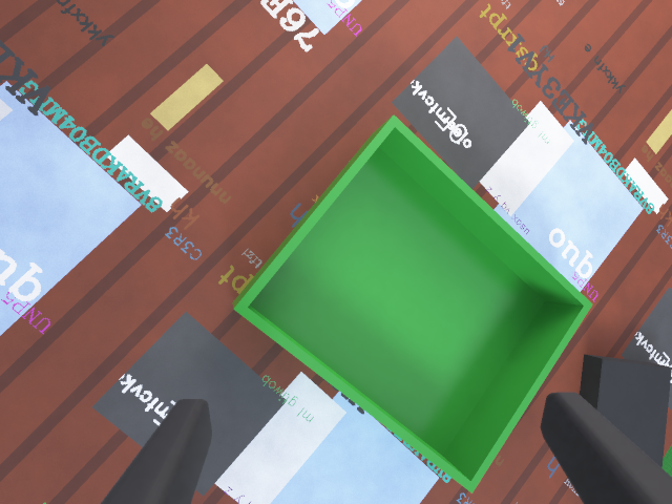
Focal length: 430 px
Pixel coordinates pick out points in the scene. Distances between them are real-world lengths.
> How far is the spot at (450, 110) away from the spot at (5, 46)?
348 mm
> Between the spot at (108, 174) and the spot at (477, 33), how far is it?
342 mm
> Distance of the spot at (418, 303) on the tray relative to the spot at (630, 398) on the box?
226 mm
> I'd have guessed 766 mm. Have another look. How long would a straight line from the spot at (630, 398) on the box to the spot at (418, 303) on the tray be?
226 mm
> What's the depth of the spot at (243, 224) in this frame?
337 mm
